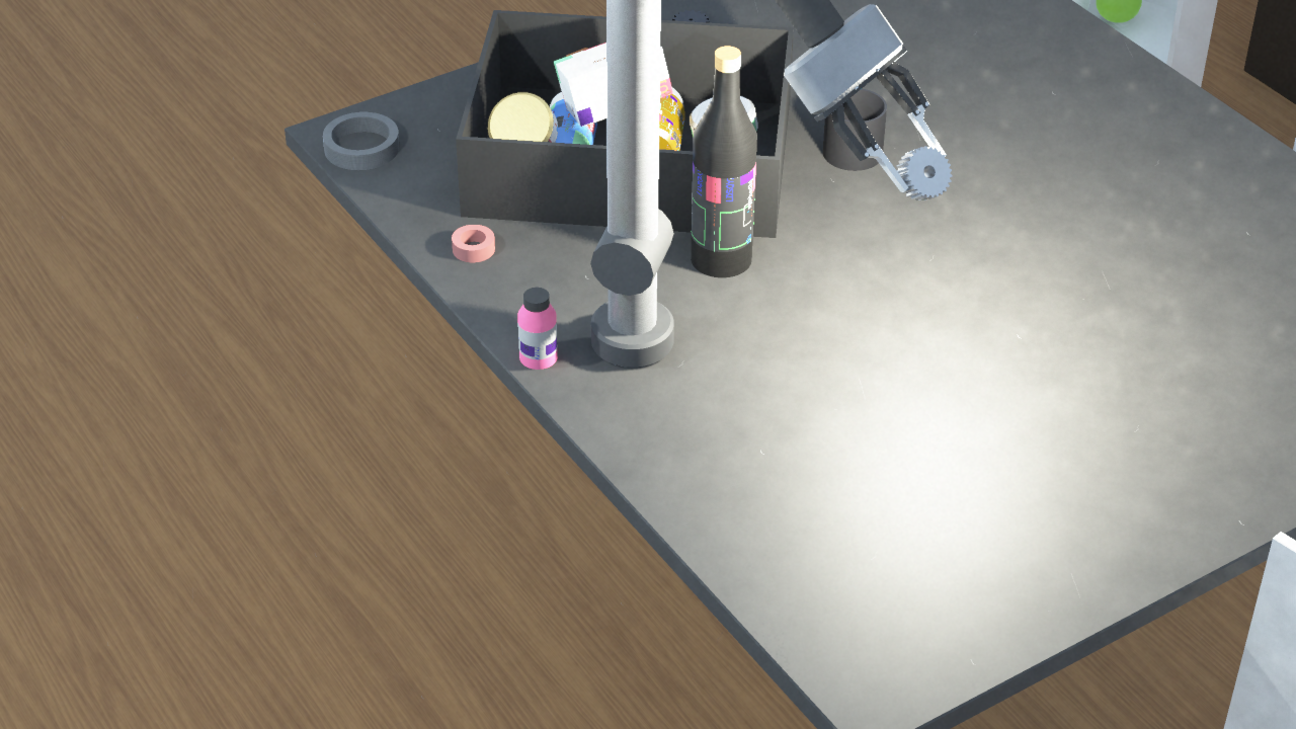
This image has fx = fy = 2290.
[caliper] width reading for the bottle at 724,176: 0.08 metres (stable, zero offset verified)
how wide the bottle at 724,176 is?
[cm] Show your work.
True size ~ 8.0 cm (your figure)
No estimate is needed, so the answer is 8.0 cm.
